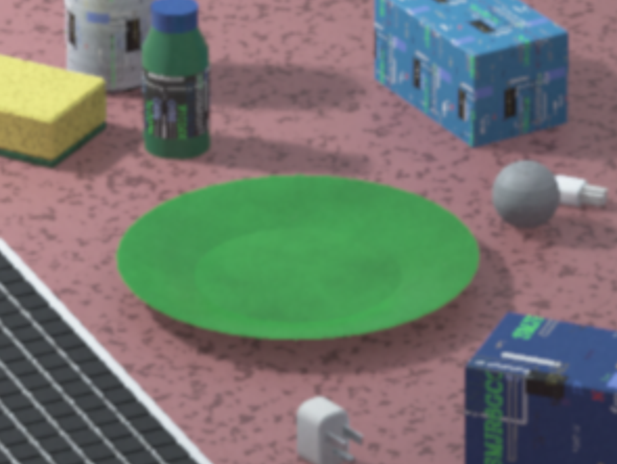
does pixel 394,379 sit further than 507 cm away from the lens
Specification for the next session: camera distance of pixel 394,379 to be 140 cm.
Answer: No
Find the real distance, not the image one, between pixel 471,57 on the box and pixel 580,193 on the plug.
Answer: 12 cm
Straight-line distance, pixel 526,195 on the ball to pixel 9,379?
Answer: 38 cm
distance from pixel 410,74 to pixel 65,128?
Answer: 24 cm
